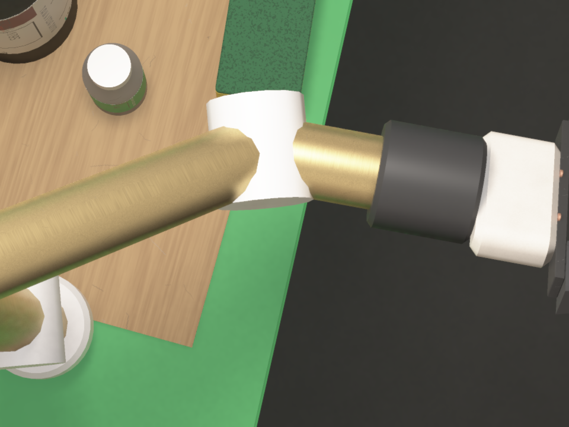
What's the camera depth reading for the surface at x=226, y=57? The depth is 133.6 centimeters.
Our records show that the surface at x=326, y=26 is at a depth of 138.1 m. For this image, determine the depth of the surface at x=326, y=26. 138.1 m can't be right. It looks like about 138.1 centimeters.
